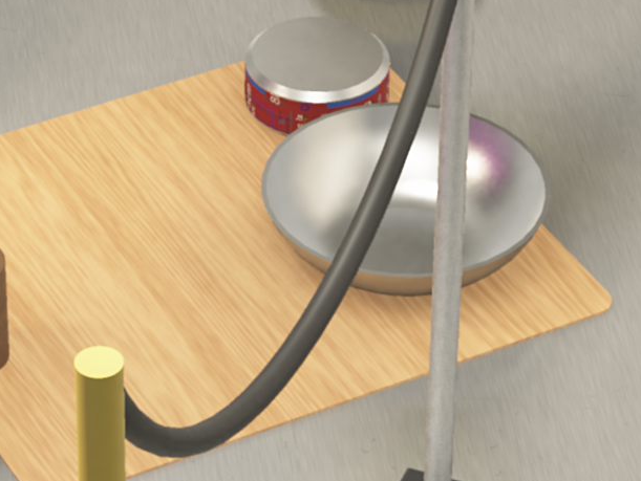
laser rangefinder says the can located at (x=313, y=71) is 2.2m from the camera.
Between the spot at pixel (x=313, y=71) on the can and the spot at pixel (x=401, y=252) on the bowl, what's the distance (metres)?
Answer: It comes to 0.14 m.
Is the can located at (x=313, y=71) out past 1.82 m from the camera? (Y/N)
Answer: Y.
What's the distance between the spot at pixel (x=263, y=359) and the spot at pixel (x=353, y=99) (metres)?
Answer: It comes to 0.21 m.
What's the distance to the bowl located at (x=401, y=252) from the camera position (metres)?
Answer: The camera is 2.12 m from the bowl located at (x=401, y=252).
